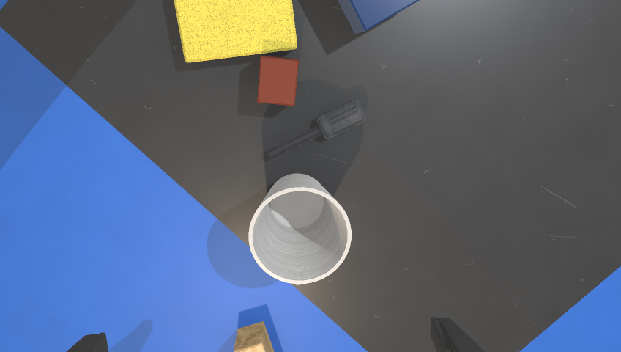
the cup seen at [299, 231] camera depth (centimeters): 47
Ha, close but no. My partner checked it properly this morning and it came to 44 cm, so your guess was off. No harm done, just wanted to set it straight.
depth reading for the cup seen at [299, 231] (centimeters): 44
